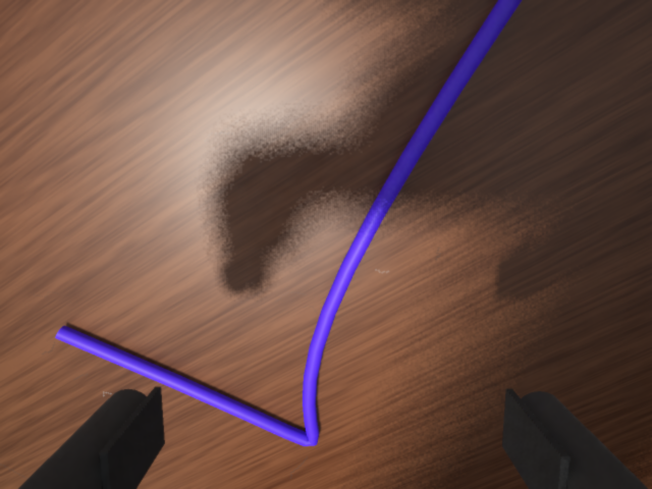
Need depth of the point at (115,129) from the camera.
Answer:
about 14.4 centimetres
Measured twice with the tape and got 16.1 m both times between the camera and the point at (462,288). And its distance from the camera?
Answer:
It looks closer to 16.1 centimetres, so I'd double-check that 16.1 m.
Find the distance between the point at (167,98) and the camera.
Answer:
about 13.9 centimetres
